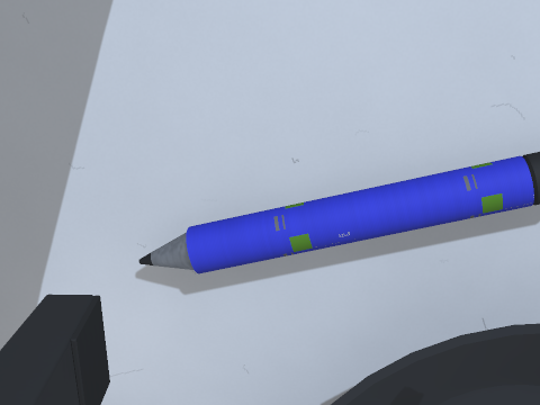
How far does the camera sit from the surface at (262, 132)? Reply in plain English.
About 6.6 in.

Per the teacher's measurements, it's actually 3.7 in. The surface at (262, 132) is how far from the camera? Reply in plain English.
From what you told me, 3.7 in.

